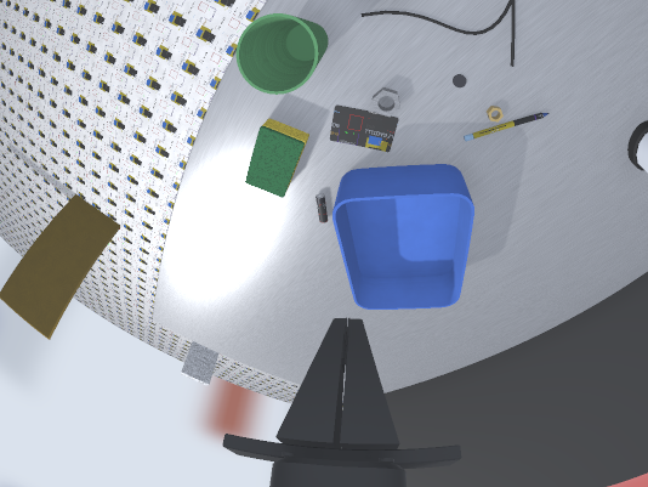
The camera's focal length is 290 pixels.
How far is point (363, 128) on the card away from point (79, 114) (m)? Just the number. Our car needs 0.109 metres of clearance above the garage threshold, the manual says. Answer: 1.84
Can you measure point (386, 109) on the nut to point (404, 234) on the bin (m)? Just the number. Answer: 0.224
